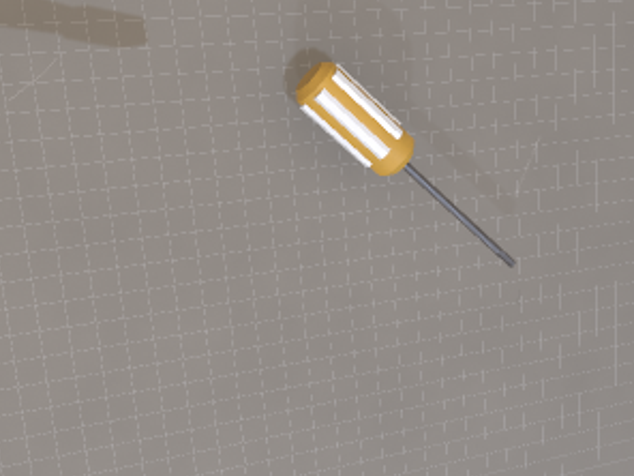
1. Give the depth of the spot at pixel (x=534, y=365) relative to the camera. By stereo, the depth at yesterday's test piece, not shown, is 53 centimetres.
40.9 centimetres
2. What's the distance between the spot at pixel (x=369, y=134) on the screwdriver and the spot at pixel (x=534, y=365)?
14.2 centimetres
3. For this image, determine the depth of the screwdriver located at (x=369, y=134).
34.5 centimetres
